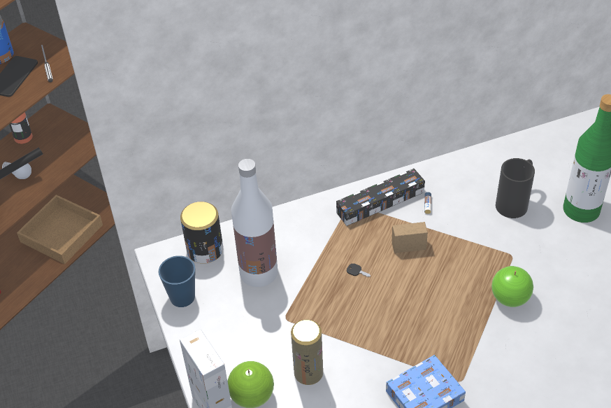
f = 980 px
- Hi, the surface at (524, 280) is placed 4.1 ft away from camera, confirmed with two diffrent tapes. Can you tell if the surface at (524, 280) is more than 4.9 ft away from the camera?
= Nope
